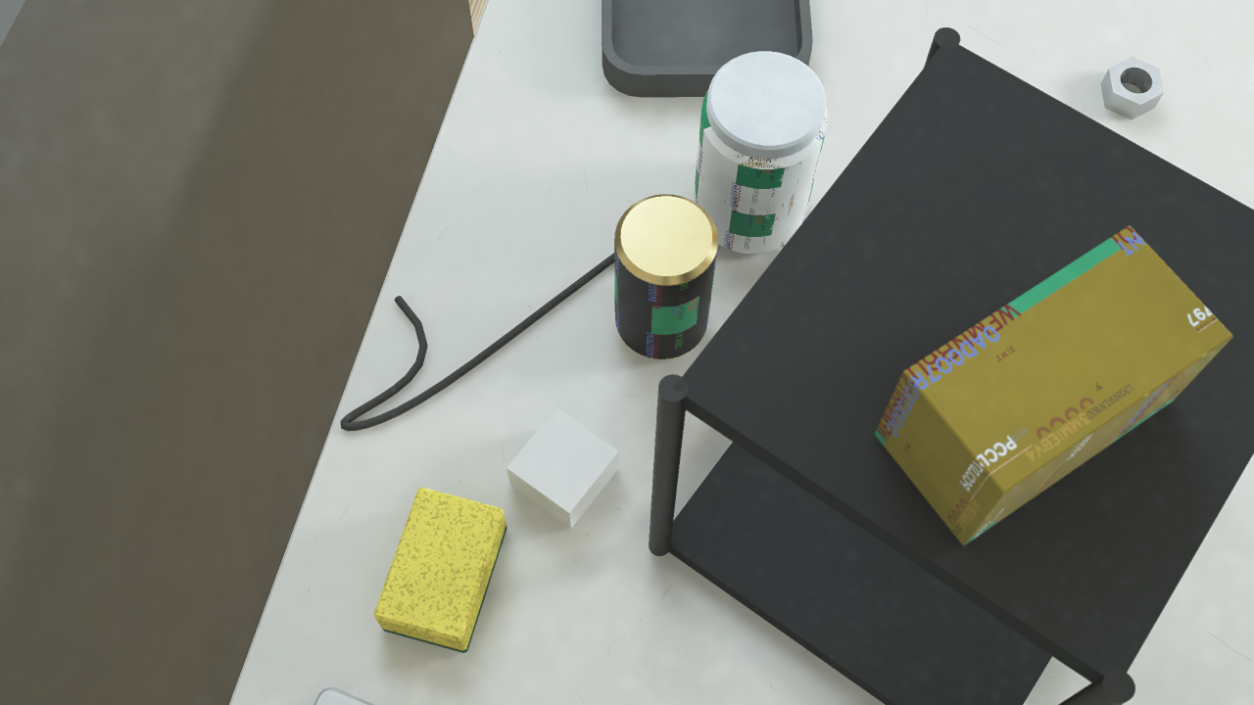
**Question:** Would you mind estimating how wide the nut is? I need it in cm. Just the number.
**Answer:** 4.3

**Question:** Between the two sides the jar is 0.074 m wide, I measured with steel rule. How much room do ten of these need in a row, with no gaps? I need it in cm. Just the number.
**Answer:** 74

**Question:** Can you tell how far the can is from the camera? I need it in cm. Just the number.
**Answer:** 80.6

